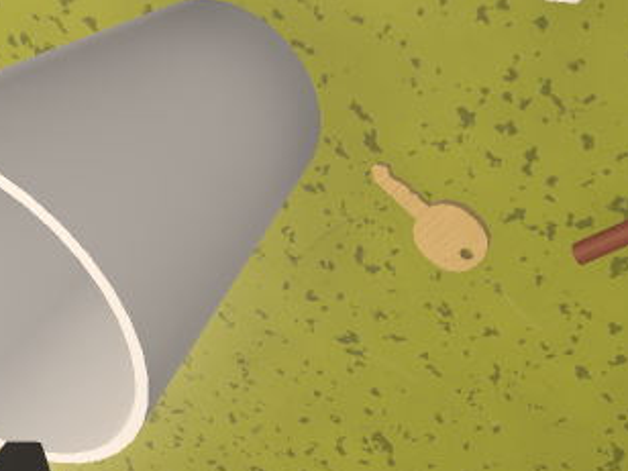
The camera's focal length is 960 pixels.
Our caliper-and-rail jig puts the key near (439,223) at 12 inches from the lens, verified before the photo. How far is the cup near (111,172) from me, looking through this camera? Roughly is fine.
The camera is 9 inches from the cup near (111,172).

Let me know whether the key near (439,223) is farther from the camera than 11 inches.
Yes.

